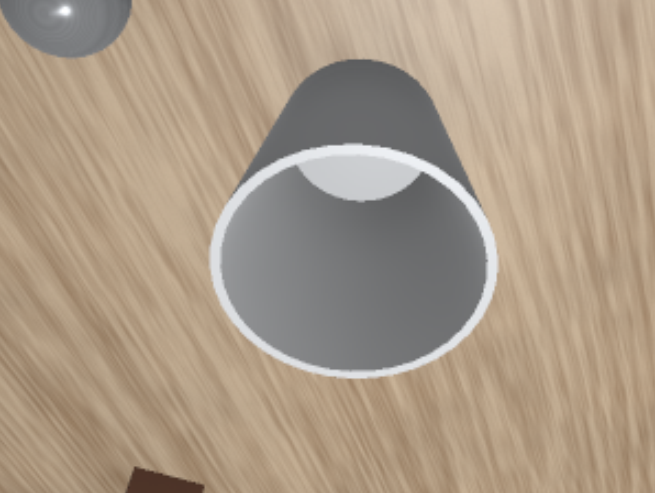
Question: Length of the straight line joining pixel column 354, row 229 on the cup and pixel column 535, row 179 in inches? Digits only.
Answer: 2.8

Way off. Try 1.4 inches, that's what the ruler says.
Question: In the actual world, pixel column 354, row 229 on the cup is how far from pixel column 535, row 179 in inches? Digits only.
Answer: 1.4

